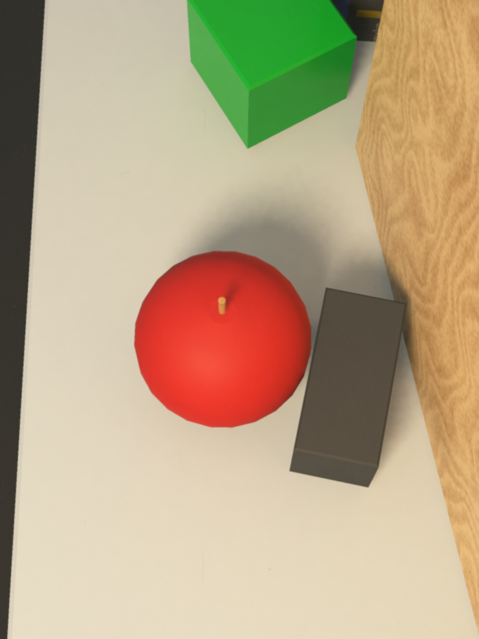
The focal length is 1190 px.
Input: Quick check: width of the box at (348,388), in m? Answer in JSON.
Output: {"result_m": 0.03}
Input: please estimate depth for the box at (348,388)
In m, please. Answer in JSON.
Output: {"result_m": 0.43}
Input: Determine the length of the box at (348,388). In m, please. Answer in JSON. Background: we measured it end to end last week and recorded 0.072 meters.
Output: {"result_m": 0.072}
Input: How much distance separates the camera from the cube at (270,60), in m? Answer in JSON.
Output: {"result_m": 0.473}
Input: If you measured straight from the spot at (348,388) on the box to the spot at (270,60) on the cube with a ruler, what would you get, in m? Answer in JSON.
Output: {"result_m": 0.135}
